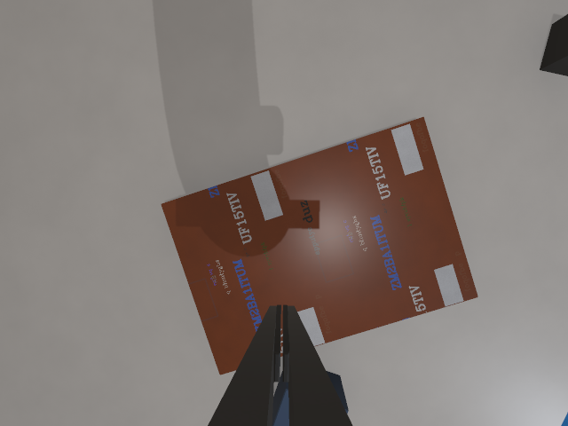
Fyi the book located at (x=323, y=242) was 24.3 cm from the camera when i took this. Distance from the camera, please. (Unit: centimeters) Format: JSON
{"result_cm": 24.3}
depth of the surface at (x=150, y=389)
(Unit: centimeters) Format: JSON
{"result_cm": 26.8}
